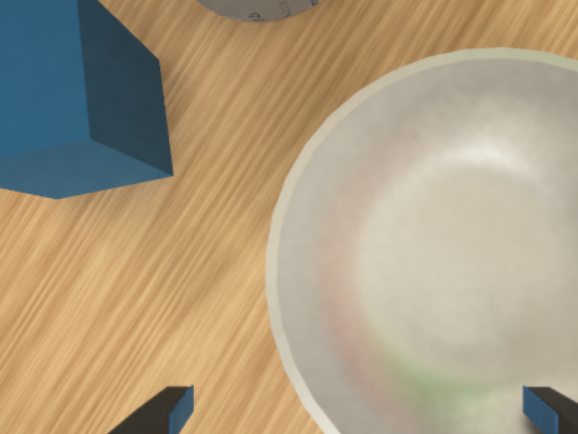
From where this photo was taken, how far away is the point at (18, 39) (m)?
0.116 metres

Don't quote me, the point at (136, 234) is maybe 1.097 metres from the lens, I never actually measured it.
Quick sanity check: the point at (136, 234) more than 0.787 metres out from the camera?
no

